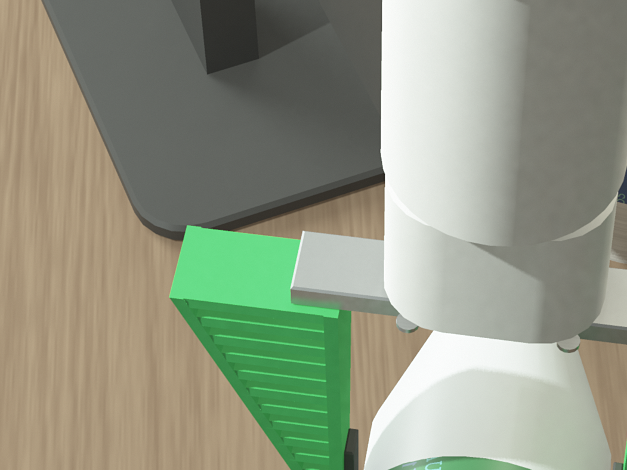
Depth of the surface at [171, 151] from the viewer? The camera sees the surface at [171, 151] at a depth of 1141mm.
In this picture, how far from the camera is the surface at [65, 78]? Relative to the camera, the surface at [65, 78] sits at a depth of 1183mm.
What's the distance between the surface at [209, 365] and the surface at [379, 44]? From the surface at [209, 365] to the surface at [379, 44] it is 186mm.
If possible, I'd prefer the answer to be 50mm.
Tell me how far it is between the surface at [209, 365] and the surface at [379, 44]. Between the surface at [209, 365] and the surface at [379, 44], the distance is 186mm.
